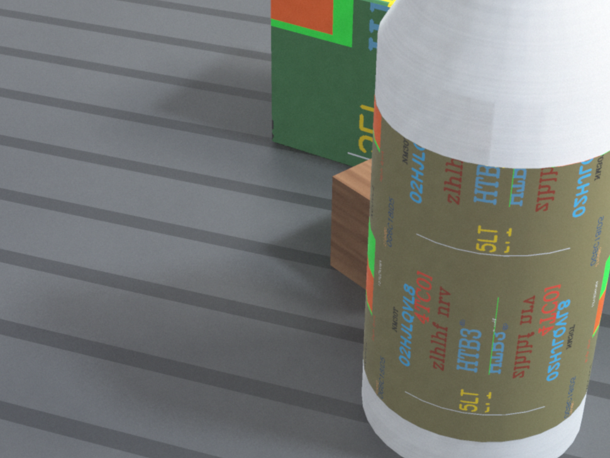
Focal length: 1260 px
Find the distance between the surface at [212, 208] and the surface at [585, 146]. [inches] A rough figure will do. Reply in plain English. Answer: The vector from the surface at [212, 208] to the surface at [585, 146] has a length of 8 inches.
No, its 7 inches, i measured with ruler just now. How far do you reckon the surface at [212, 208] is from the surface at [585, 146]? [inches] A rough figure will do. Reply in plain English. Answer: The segment joining the surface at [212, 208] and the surface at [585, 146] has a length of 7 inches.
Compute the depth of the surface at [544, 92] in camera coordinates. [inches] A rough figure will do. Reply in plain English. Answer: The camera depth at the surface at [544, 92] is 10 inches.
